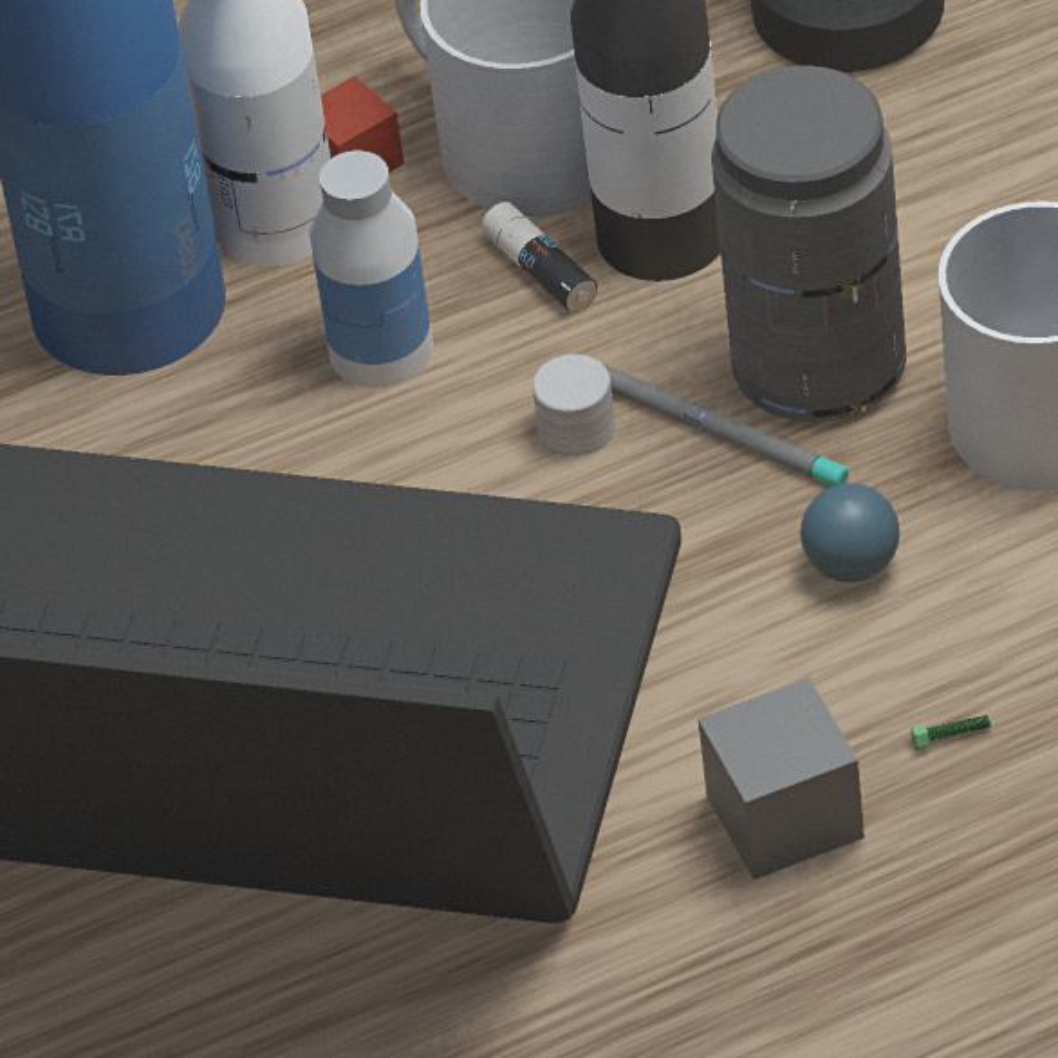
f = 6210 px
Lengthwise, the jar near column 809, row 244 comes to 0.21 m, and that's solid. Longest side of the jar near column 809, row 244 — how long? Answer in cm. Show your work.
Physical size: about 21.0 cm, as given
So the length is 21.0 cm.
